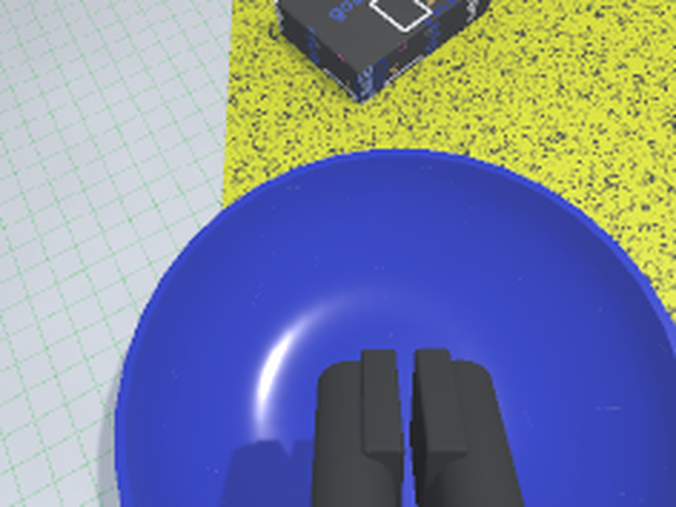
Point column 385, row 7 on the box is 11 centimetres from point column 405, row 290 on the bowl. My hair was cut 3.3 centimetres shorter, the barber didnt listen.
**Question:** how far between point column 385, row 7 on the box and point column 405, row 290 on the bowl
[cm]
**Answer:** 11 centimetres

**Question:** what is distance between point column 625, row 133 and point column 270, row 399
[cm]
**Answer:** 16 centimetres

